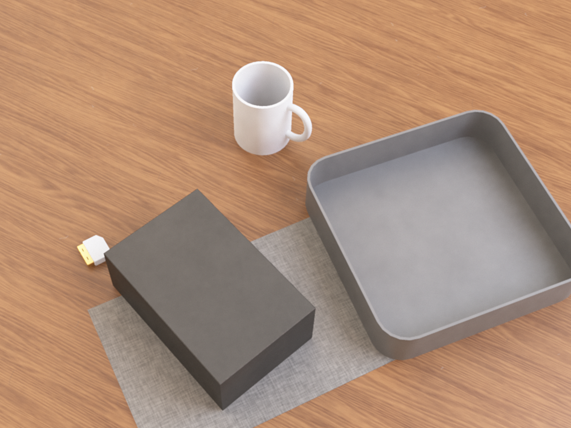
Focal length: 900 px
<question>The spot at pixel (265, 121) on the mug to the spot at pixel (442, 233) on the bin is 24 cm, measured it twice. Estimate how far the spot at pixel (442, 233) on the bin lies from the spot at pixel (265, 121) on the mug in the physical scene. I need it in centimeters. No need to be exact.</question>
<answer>24 cm.</answer>
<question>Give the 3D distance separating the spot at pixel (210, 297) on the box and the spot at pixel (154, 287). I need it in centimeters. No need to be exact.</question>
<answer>6 cm.</answer>
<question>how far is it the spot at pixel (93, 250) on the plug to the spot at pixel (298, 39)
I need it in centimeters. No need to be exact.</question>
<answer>40 cm.</answer>
